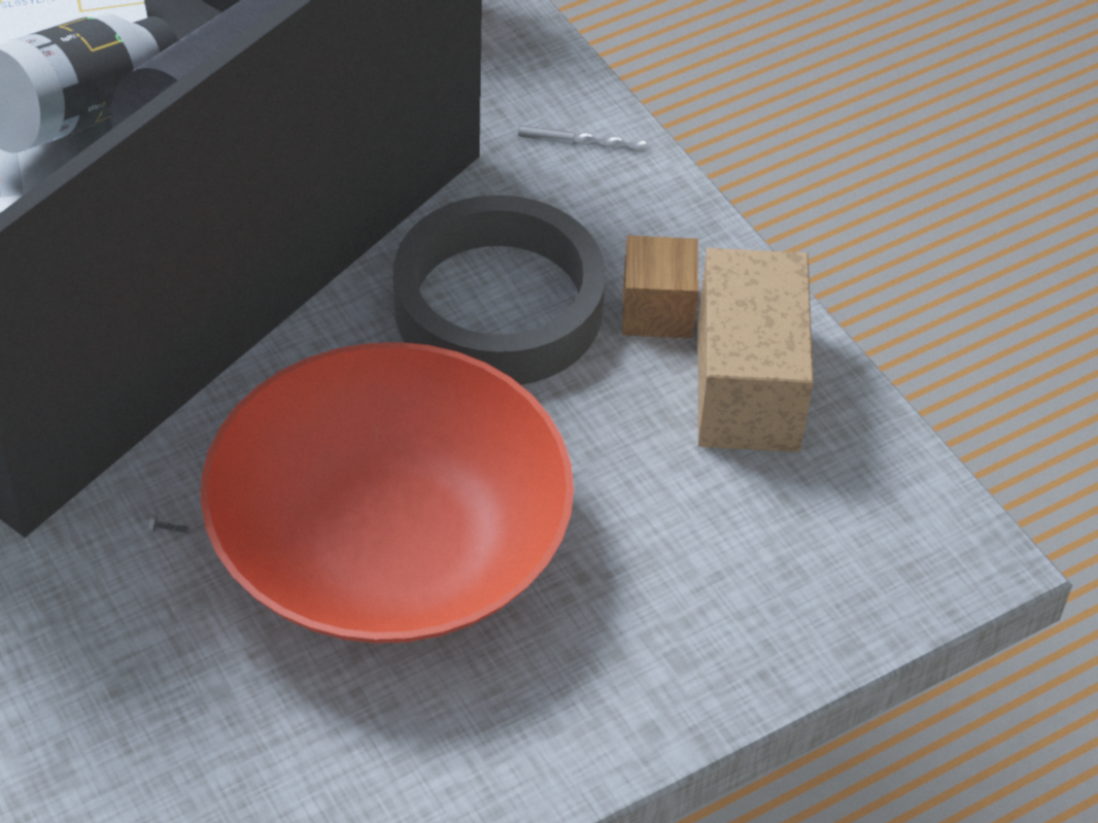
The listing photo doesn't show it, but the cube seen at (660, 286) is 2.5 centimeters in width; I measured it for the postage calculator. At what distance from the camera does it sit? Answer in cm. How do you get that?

Real size = 2.5 cm (as stated)
Endpoints: (623, 285), (697, 288)
Size in the image = sqrt((697 - 623)^2 + (288 - 285)^2) = 74 px
Focal length: about 2280 px
Depth = focal length * real size / size in the image = 2280 * 2.5 / 74 = 77.0 cm
